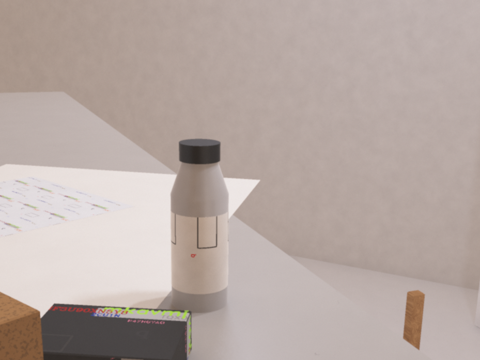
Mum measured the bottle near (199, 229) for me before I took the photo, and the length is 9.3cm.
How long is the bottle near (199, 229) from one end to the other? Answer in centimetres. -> 9.3cm, going by the figure you gave.
